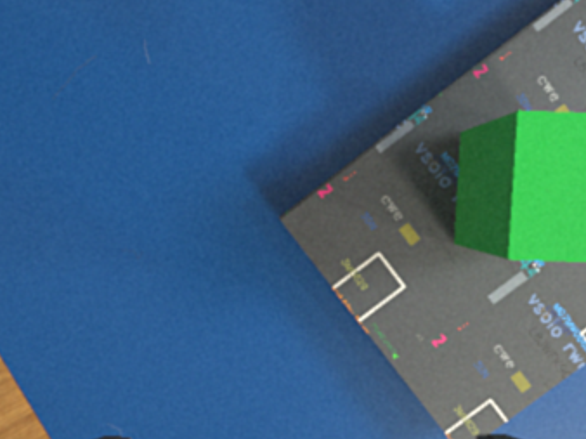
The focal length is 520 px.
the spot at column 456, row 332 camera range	20.1cm
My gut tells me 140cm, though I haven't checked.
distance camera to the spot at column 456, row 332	20.1cm
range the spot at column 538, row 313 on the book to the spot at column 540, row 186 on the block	7.3cm
